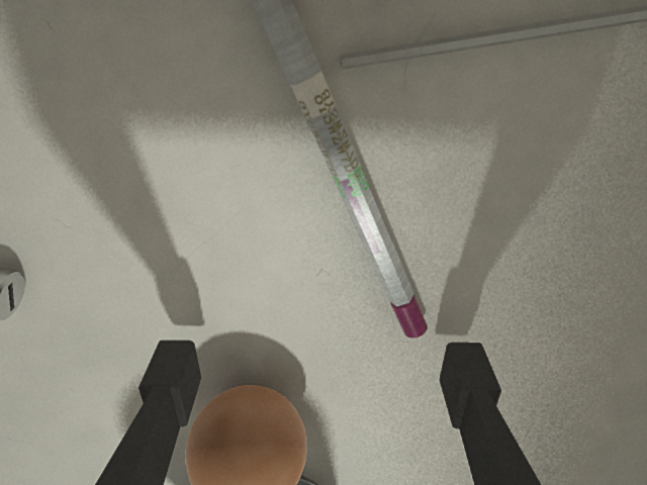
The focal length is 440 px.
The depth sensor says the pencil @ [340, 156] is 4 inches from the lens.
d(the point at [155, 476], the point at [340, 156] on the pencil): 3 inches
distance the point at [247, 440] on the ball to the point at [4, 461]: 5 inches
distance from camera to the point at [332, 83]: 4 inches
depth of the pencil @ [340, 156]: 4 inches
